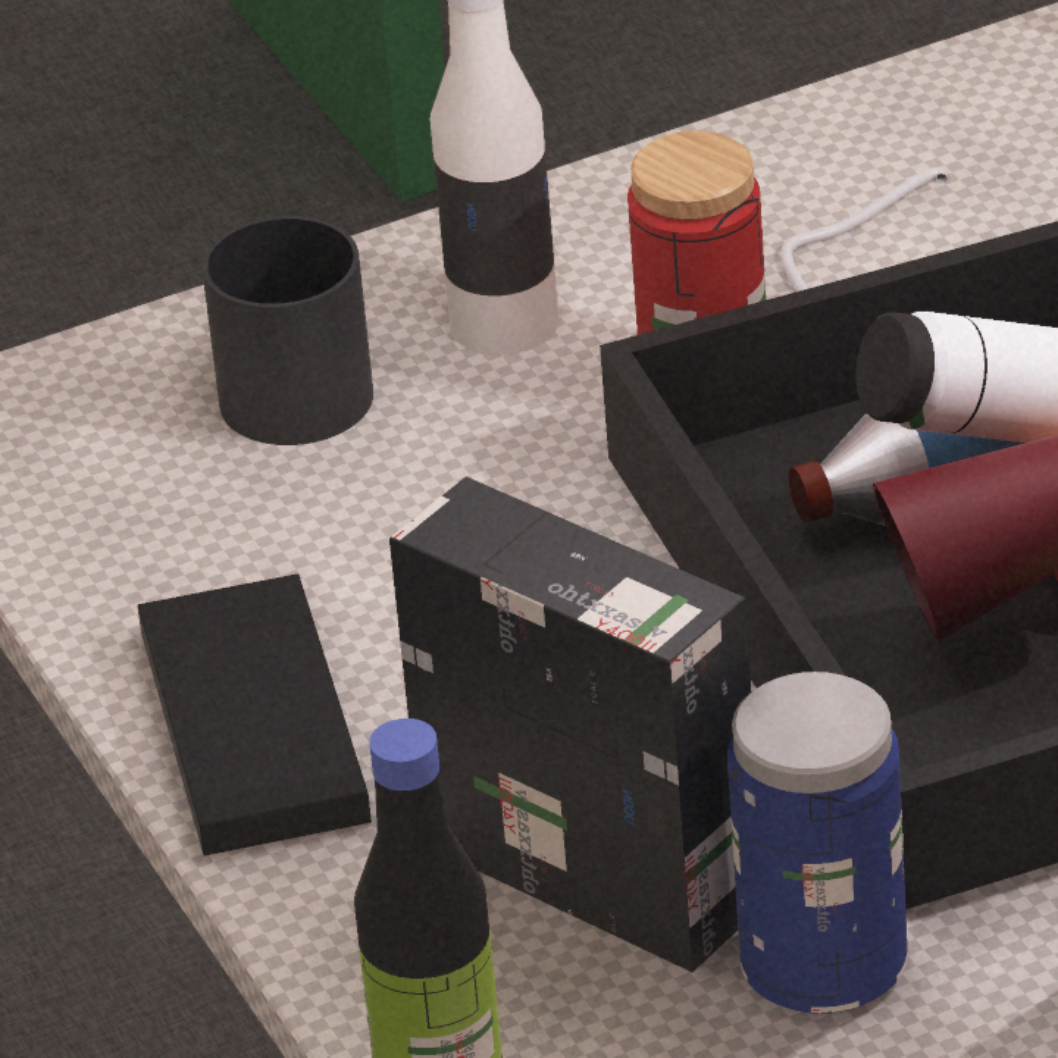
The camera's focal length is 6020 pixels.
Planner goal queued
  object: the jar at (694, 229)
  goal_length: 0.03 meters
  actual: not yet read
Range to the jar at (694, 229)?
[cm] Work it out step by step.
Physical size ≈ 9.9 cm
Edge pixels: (689, 131), (702, 317)
Size in the image = √((702 − 689)² + (317 − 131)²) = 186 px
Distance from the camera = focal length × physical size ÷ size in the image = 6020 × 9.9 ÷ 186 = 320.4 cm
